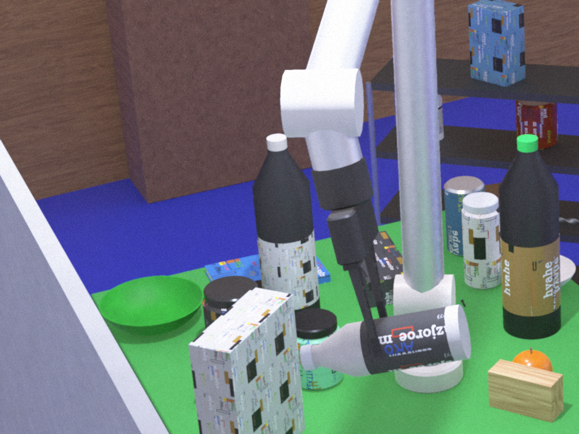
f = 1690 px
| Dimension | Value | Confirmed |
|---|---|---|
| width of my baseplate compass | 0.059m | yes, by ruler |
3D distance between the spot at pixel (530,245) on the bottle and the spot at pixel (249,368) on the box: 0.51m
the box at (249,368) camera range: 2.2m
